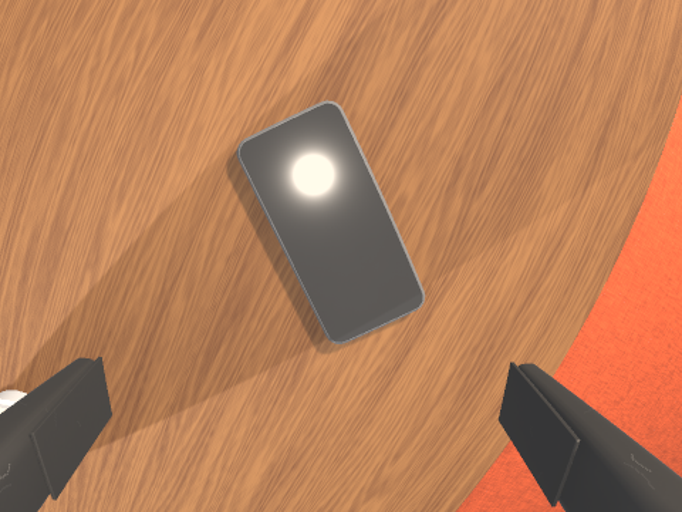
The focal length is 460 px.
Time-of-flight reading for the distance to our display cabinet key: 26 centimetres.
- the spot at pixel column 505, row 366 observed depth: 33.1 centimetres
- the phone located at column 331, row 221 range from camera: 28.9 centimetres
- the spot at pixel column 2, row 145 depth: 26.7 centimetres
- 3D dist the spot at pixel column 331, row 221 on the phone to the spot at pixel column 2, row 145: 24.9 centimetres
